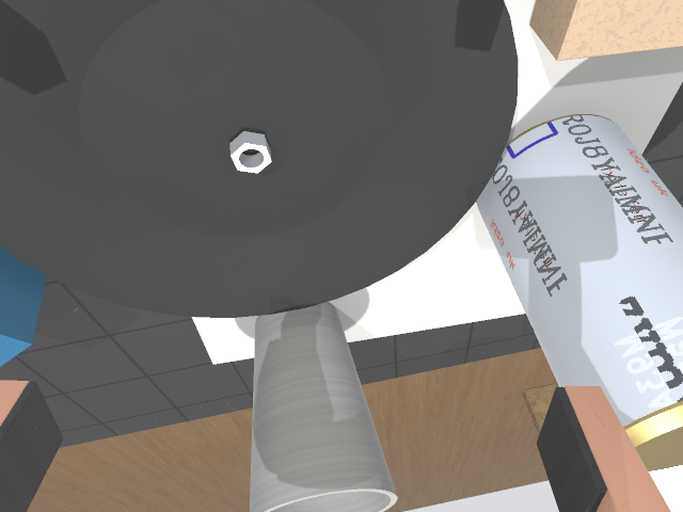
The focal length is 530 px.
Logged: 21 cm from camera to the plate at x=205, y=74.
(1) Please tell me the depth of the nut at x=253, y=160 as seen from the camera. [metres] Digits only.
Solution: 0.243
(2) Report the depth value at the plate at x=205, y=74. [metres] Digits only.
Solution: 0.21
